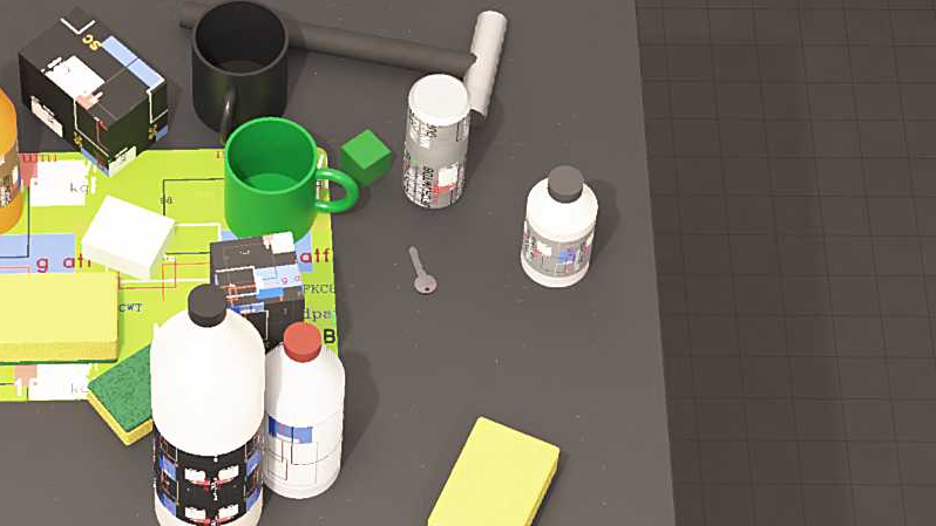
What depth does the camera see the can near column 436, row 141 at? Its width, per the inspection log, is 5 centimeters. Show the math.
Actual size ≈ 5.0 cm (from the question)
Endpoints: (406, 139), (467, 143)
Apparent size = √((467 - 406)² + (143 - 139)²) = 61 px
Focal length ≈ 3530 px
Depth = focal length × actual size / apparent size = 3530 × 5.0 / 61 = 289.3 cm
